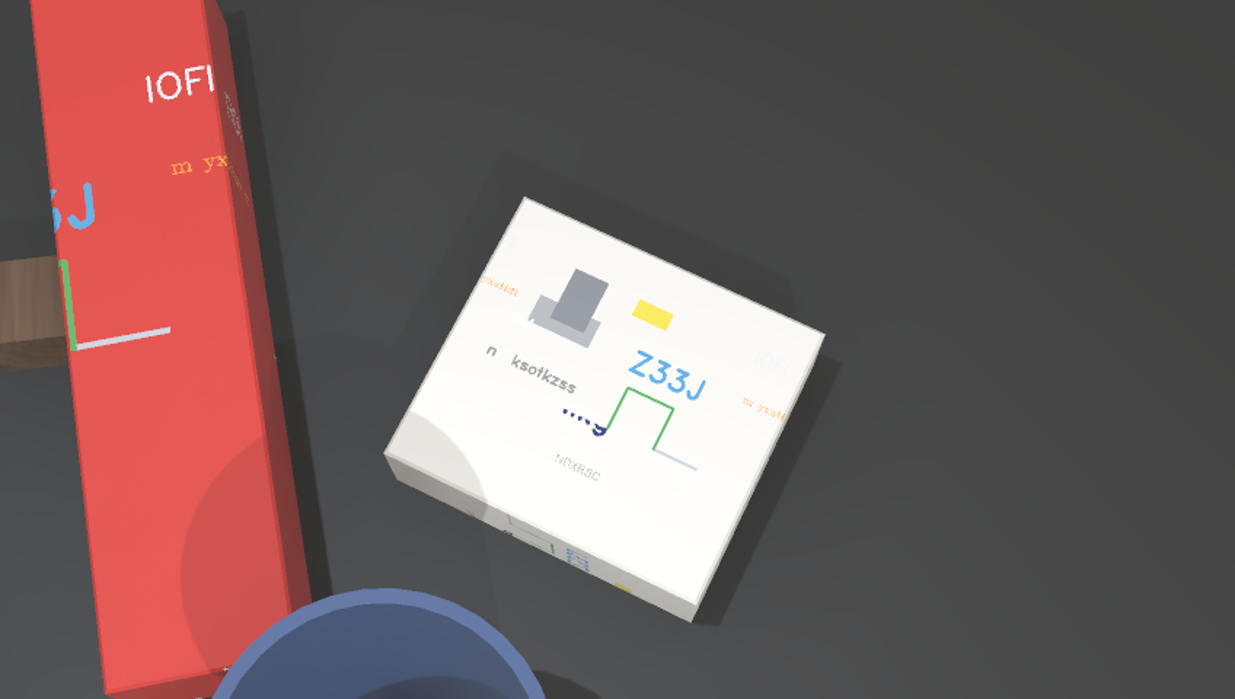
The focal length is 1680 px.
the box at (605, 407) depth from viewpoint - 41.5 cm
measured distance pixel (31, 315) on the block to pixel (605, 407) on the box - 14.9 cm
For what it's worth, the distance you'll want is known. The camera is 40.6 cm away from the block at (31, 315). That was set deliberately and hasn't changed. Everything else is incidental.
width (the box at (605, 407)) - 8 cm
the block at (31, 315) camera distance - 40.6 cm
